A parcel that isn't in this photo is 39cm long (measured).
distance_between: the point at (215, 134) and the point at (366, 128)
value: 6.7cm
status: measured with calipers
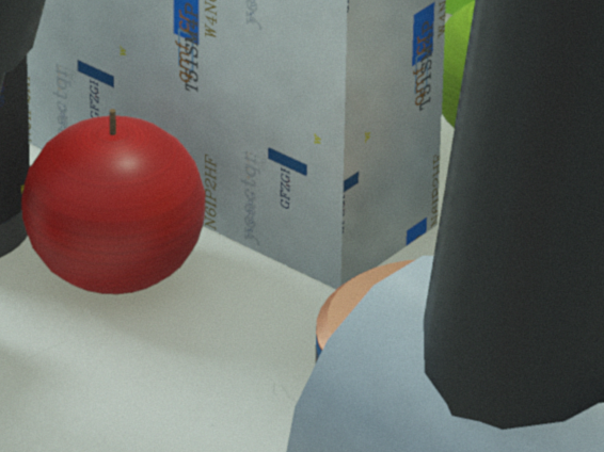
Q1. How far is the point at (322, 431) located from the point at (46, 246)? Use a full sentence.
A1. Between the point at (322, 431) and the point at (46, 246), the distance is 39.3cm.

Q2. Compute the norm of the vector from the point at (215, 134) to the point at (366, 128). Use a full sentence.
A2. The direct distance between the point at (215, 134) and the point at (366, 128) works out to 6.7cm.

